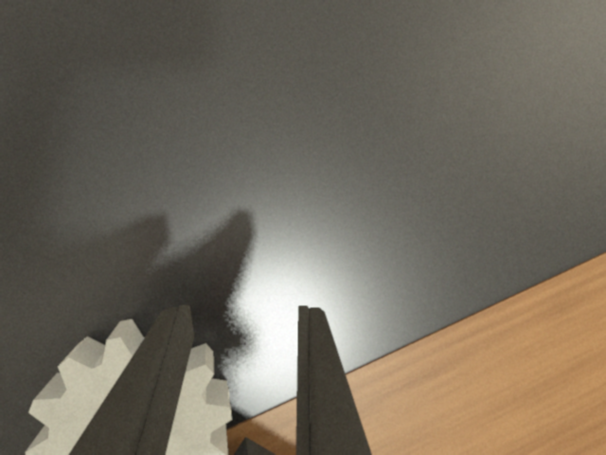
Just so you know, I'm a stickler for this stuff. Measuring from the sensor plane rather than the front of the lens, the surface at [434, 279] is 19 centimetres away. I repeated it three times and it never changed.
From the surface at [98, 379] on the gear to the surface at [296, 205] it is 7.9 centimetres.
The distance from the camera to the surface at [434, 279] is 19 centimetres.
